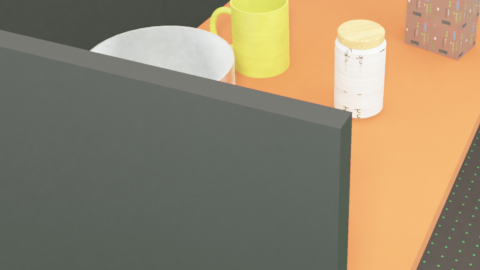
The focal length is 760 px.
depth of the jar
1042 mm.
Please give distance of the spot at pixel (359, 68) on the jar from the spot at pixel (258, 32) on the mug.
189 mm.
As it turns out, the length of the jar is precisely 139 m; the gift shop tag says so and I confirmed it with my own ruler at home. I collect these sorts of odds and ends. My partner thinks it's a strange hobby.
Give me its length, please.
Roughly 139 mm. The 139 m figure must have the wrong number or unit.
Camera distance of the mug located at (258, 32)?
1148 mm.
